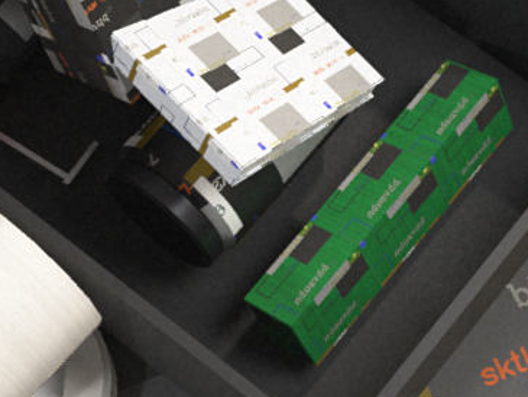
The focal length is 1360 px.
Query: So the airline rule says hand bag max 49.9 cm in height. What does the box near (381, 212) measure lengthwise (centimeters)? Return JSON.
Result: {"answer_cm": 20.4}
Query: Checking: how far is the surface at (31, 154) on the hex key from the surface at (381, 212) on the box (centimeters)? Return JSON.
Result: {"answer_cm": 22.7}
